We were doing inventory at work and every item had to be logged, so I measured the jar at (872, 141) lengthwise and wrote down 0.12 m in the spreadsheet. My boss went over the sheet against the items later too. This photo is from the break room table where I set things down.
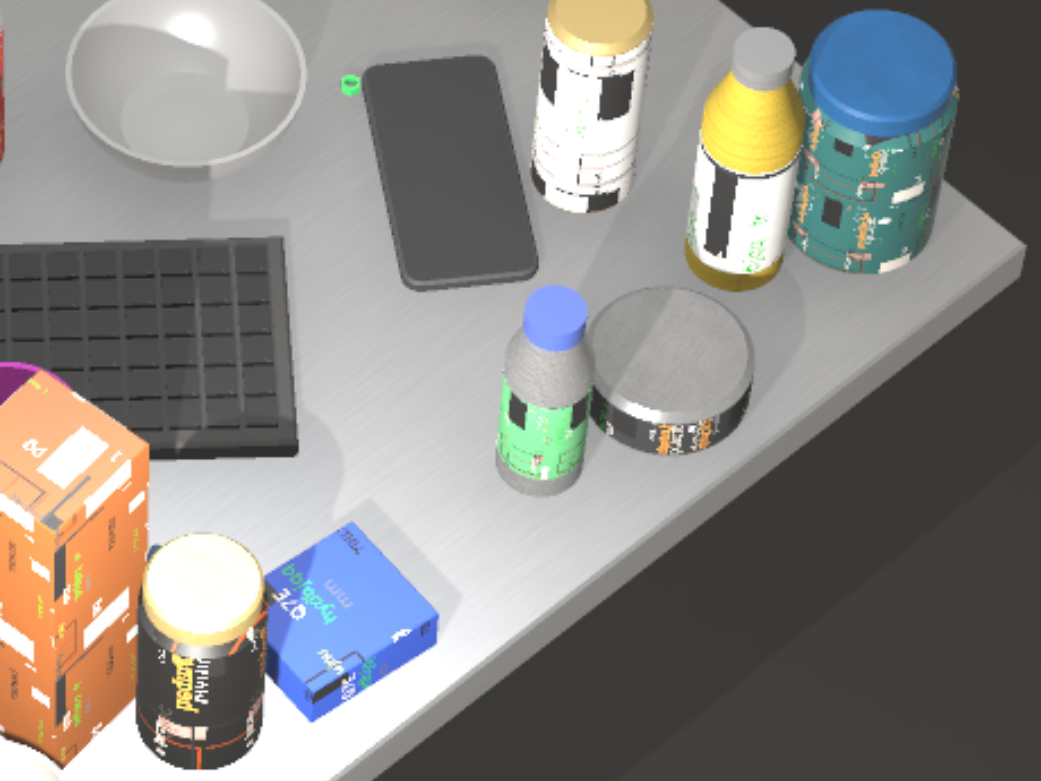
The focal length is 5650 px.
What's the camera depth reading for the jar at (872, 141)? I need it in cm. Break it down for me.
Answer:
Actual size = 12.0 cm (your figure)
Edge pixels: (865, 272), (885, 10)
Size in the image = √((885 − 865)² + (272 − 10)²) = 263 px
Depth = focal length × actual size / size in the image = 5650 × 12.0 / 263 = 257.8 cm
